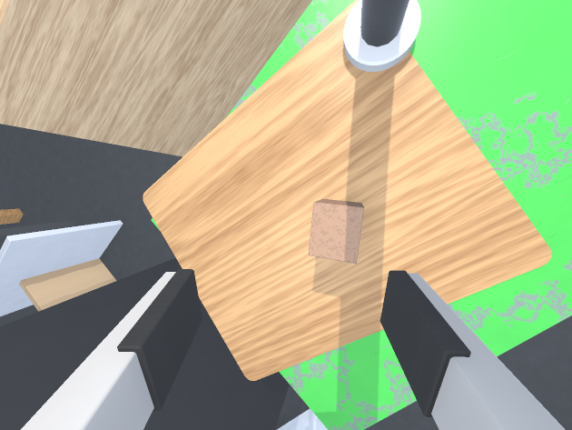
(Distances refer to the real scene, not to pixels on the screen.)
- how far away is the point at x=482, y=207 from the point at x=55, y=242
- The 3D distance between the point at x=55, y=242 and the point at x=482, y=207 comes to 200.5 centimetres.
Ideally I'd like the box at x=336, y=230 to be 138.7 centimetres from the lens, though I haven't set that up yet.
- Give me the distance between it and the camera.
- Along the camera's viewing axis, the box at x=336, y=230 is 26 centimetres out.
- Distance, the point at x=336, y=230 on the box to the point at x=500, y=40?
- The 3D distance between the point at x=336, y=230 on the box and the point at x=500, y=40 comes to 29.6 centimetres.
